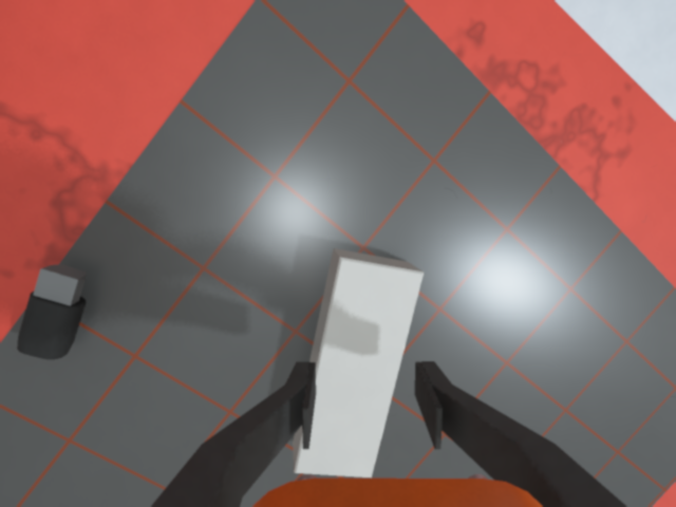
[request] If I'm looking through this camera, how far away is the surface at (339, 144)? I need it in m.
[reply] 0.179
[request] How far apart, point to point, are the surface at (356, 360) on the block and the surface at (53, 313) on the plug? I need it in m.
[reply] 0.139
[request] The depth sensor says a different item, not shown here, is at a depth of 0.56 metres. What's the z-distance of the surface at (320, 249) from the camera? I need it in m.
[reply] 0.188
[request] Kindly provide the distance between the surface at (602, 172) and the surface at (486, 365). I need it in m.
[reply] 0.129
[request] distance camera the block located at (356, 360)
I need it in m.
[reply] 0.177
